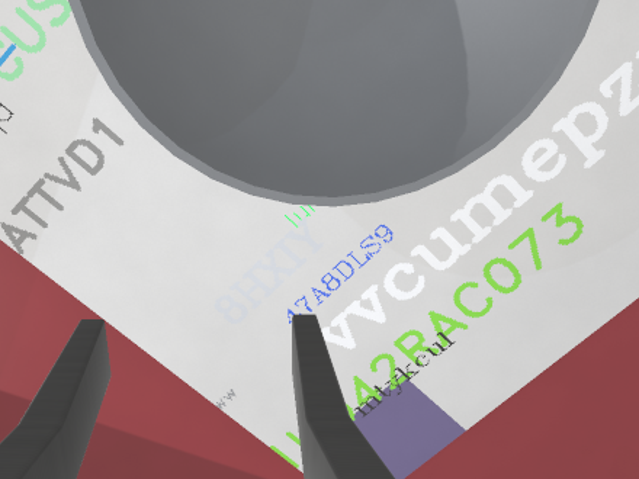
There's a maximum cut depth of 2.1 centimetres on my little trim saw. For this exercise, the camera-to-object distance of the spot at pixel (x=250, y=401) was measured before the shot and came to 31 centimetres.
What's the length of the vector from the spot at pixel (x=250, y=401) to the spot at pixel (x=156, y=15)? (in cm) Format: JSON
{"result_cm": 19.5}
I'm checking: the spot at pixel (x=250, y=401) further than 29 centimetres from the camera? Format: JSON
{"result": true}
